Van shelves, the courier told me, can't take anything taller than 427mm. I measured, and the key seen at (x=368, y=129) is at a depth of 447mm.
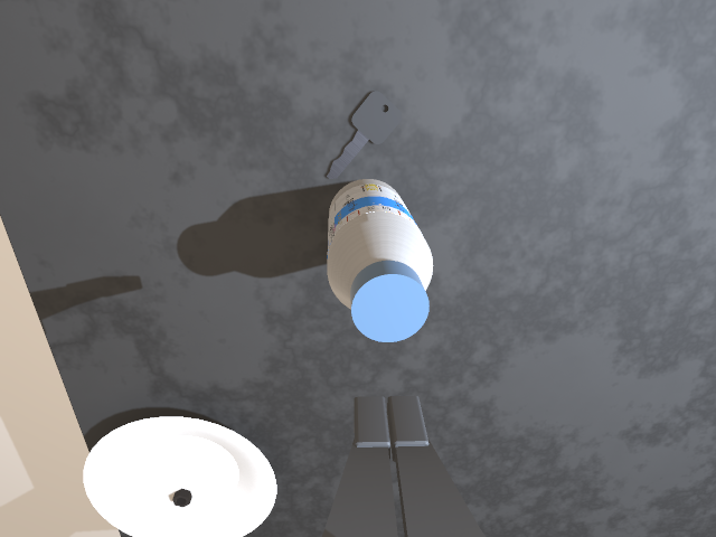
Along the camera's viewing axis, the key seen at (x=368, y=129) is 447mm out.
